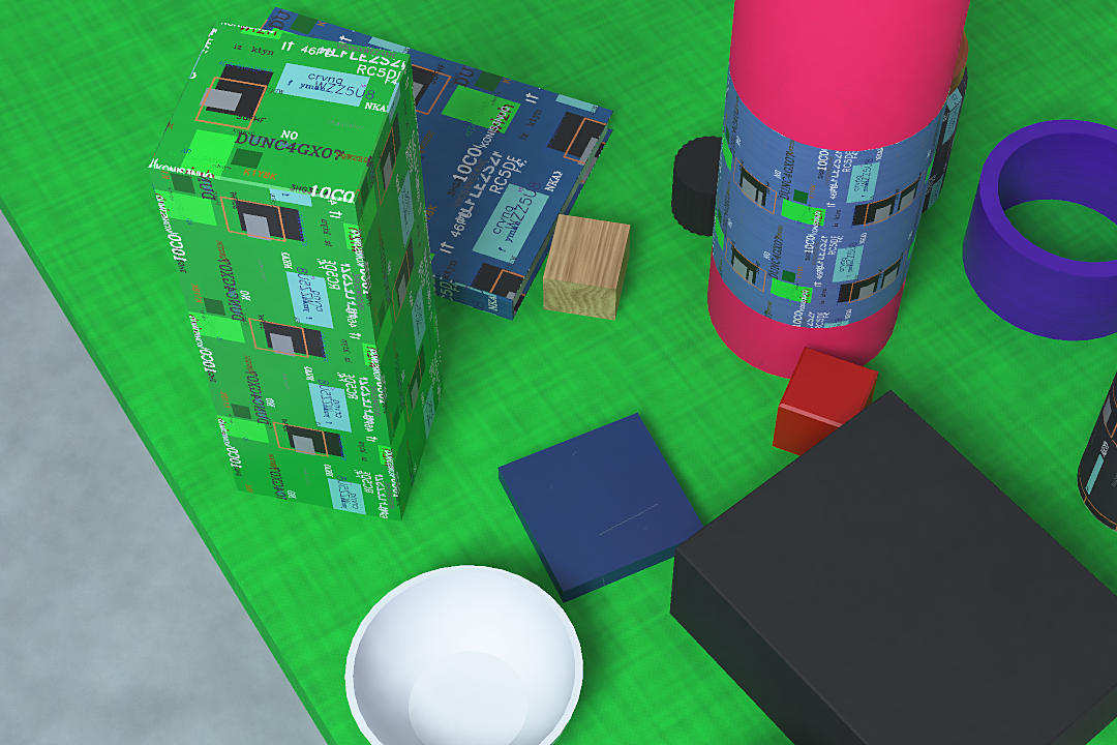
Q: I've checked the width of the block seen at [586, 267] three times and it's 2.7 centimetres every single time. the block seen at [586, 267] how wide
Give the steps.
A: True size ≈ 2.7 cm (given)
Answer: 2.7 cm
